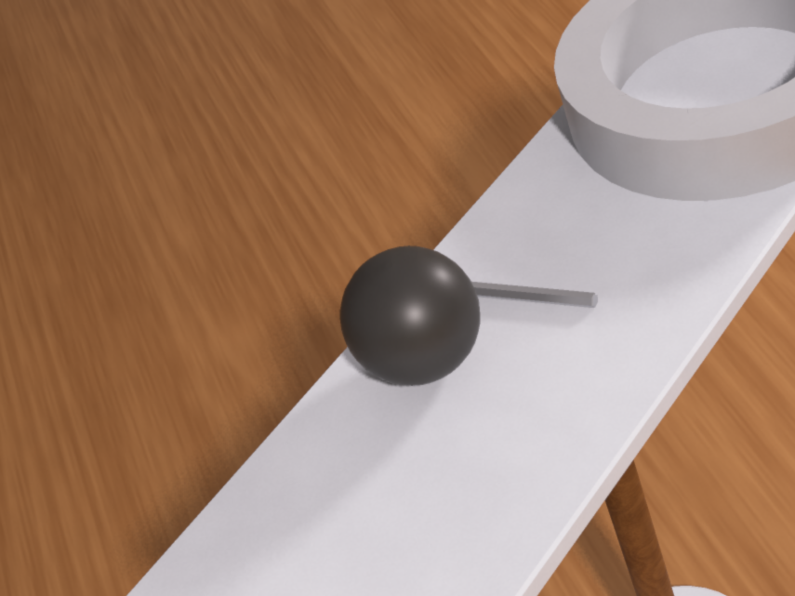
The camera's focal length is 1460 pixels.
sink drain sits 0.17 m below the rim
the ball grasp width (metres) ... 0.039
